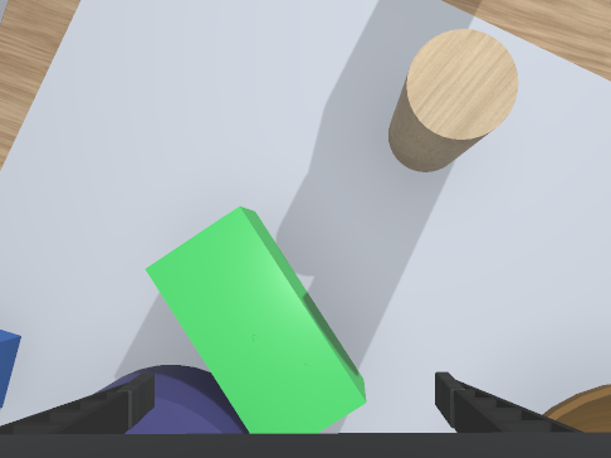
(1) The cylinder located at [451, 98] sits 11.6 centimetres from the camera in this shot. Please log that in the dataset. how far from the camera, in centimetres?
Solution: 11.6 centimetres
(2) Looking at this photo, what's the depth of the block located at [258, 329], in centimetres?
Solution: ~14.8 centimetres
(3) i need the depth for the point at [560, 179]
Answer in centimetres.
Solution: ~16.5 centimetres
